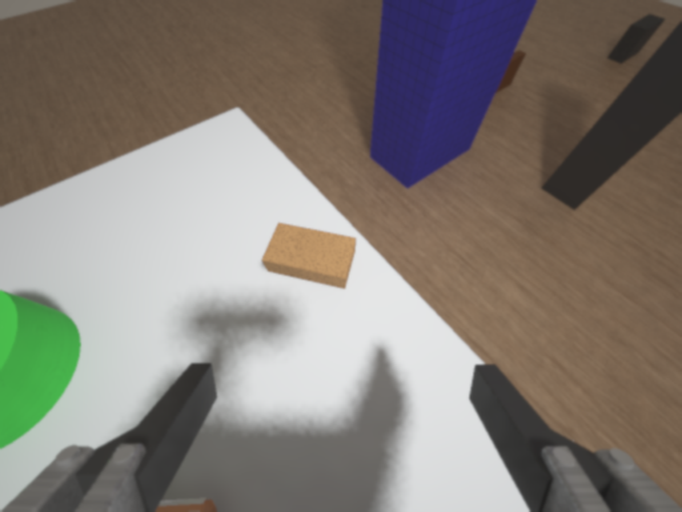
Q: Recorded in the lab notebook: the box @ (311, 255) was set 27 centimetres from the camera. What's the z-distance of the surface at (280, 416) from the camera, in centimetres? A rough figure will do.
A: That's 23 centimetres.
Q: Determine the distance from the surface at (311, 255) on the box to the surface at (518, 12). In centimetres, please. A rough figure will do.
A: Straight line: 167 centimetres.
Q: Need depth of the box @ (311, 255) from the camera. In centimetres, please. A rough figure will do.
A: Depth: 27 centimetres.
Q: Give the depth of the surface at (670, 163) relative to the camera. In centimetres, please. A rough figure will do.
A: The camera is 186 centimetres from the surface at (670, 163).
